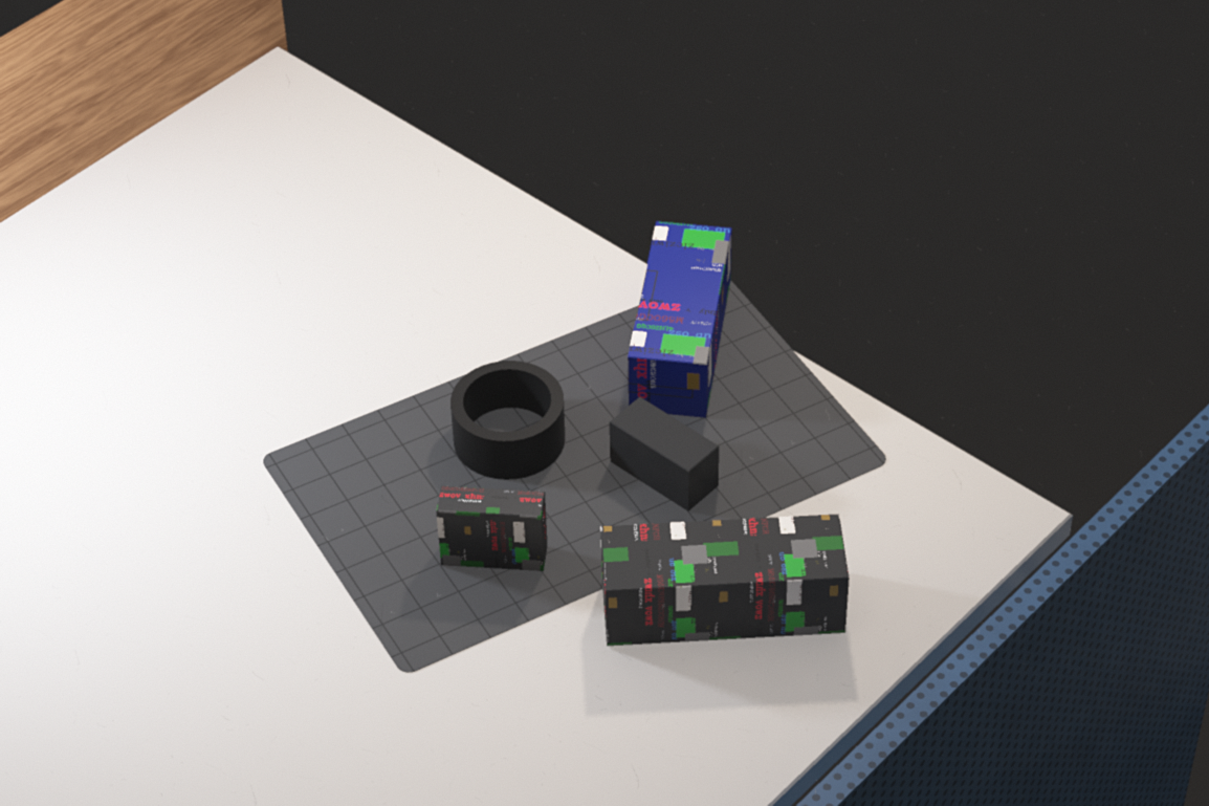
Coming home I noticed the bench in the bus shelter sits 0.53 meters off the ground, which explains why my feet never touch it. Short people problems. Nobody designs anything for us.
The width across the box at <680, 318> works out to 0.08 meters.
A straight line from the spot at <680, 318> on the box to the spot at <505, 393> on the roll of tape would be 0.17 meters long.
